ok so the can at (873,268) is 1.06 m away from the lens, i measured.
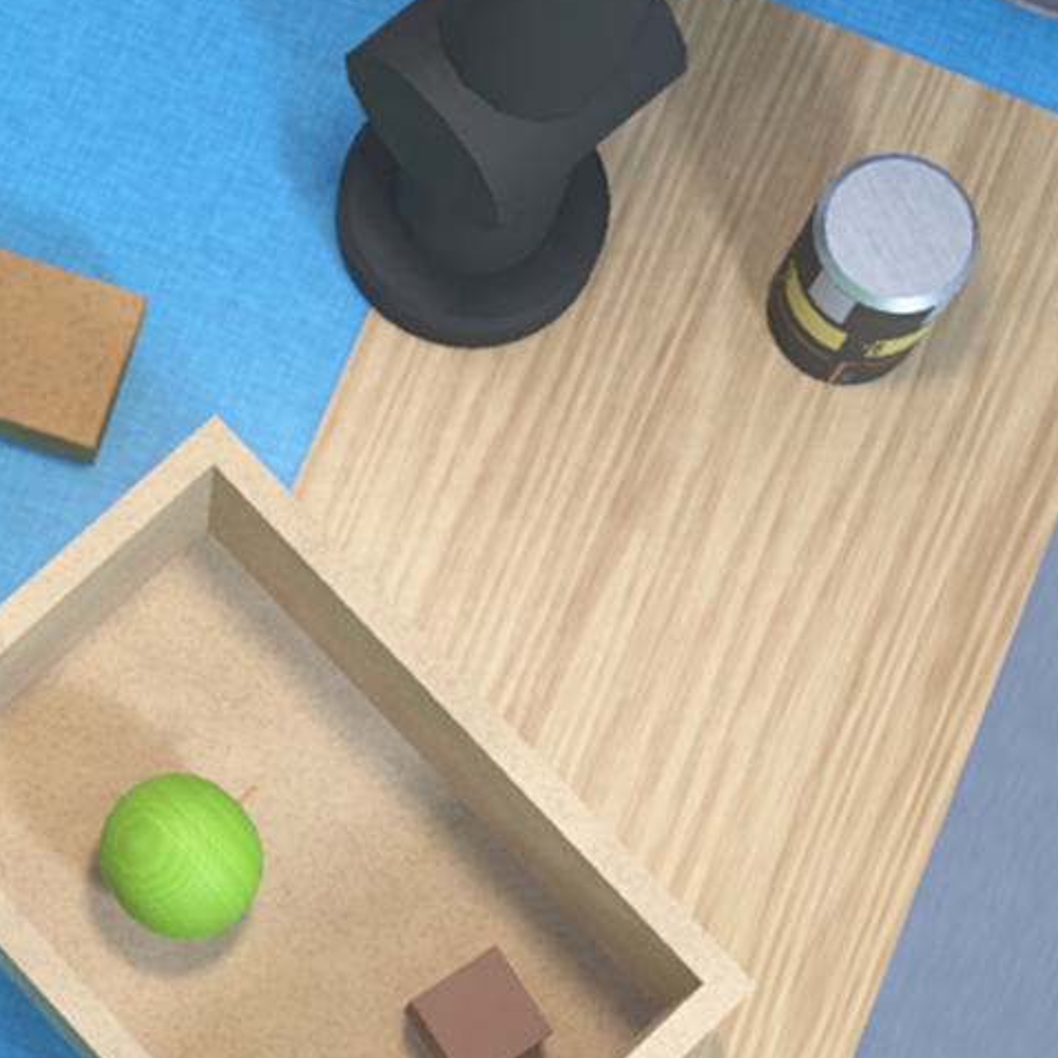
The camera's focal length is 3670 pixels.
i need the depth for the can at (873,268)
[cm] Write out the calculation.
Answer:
Distance ≈ 106.0 cm, as given
No estimate is needed, so the answer is 106.0 cm.
